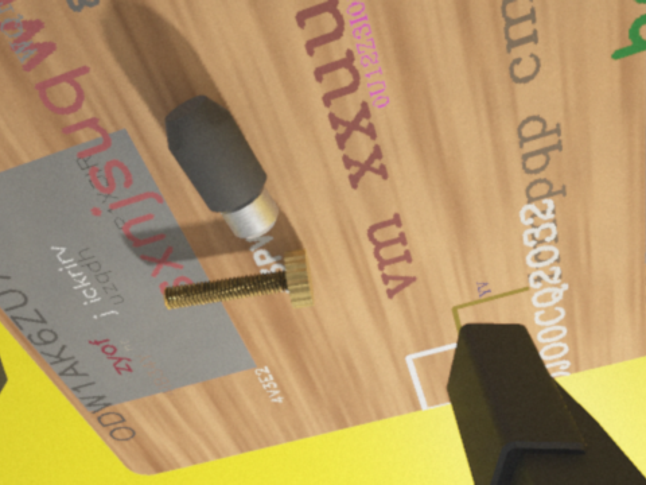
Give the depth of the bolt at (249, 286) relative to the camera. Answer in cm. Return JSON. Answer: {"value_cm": 18.5}
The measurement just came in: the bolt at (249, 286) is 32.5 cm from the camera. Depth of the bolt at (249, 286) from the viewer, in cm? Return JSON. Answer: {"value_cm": 32.5}
